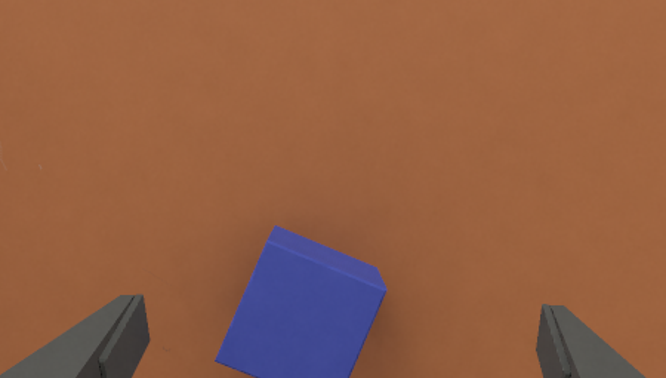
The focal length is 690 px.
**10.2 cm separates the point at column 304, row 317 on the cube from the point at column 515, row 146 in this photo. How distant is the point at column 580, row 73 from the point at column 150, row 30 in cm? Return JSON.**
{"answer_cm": 15.8}

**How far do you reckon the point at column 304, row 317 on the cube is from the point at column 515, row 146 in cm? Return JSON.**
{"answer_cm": 10.2}

